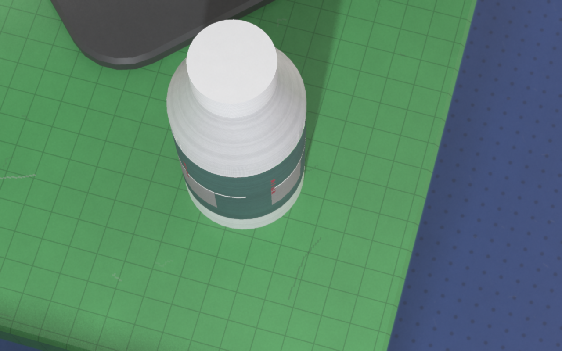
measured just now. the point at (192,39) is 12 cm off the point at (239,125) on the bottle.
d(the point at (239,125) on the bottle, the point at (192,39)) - 12 cm
